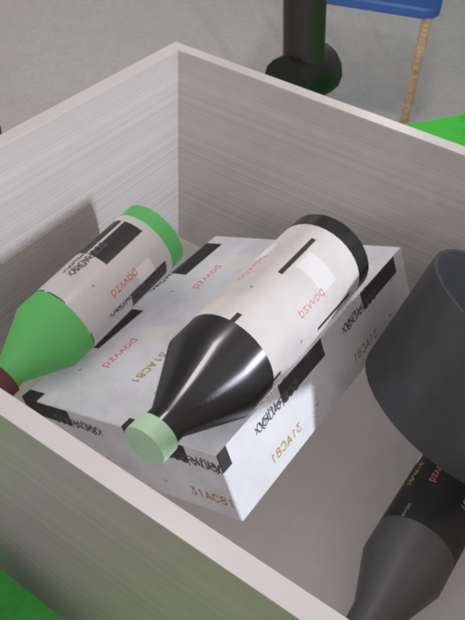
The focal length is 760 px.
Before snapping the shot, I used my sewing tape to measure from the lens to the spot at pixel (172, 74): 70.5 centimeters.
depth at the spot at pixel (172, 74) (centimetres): 70.5
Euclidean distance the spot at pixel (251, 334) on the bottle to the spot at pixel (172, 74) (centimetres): 33.9
